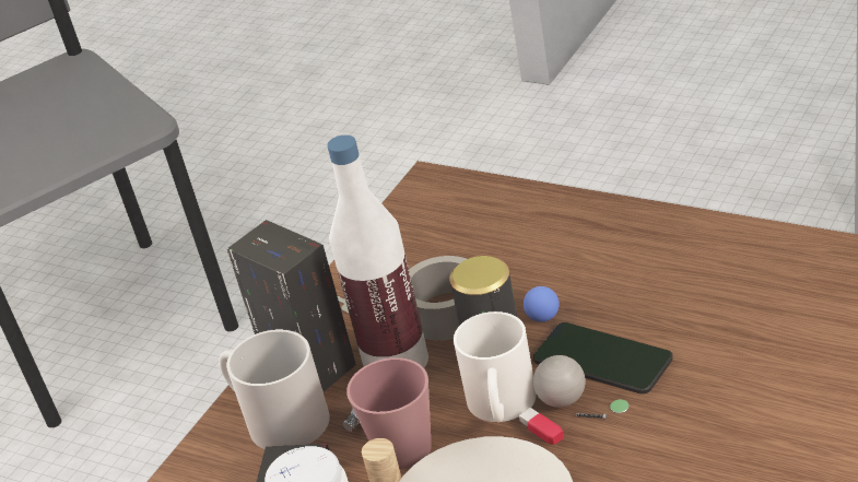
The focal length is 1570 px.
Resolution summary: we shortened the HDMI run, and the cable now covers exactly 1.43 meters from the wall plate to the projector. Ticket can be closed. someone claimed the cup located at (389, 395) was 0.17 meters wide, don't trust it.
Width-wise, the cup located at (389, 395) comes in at 0.08 meters.
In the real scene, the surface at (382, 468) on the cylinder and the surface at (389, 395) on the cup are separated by 0.12 meters, point to point.
